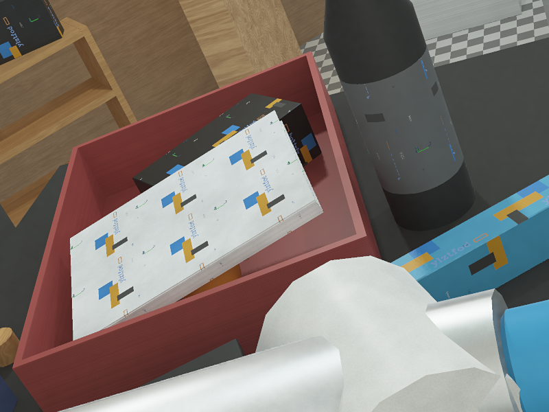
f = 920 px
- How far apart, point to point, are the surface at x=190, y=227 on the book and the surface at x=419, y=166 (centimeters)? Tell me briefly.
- It's about 20.2 cm.
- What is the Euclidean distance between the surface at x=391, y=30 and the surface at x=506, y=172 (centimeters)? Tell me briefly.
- Close to 19.8 cm.
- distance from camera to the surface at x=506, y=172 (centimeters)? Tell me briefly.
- It's 82.5 cm away.
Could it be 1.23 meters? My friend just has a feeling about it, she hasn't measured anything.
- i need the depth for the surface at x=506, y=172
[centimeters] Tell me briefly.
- Close to 82.5 cm.
